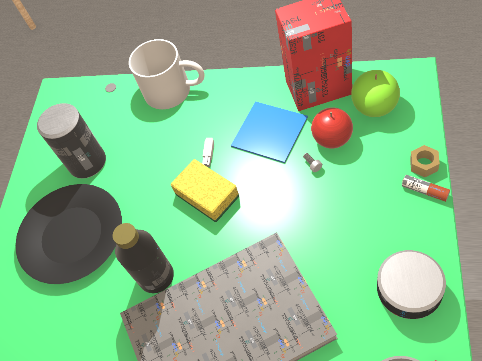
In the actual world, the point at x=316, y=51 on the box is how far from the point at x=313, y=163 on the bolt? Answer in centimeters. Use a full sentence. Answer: From the point at x=316, y=51 on the box to the point at x=313, y=163 on the bolt it is 16.6 cm.
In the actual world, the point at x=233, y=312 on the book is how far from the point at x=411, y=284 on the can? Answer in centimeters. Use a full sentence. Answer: From the point at x=233, y=312 on the book to the point at x=411, y=284 on the can it is 23.4 cm.
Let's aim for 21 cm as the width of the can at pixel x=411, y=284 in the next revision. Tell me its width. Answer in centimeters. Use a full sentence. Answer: For the can at pixel x=411, y=284, the width is 8.3 cm.
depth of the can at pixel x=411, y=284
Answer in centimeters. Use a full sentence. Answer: The can at pixel x=411, y=284 sits 74.9 cm from the camera.
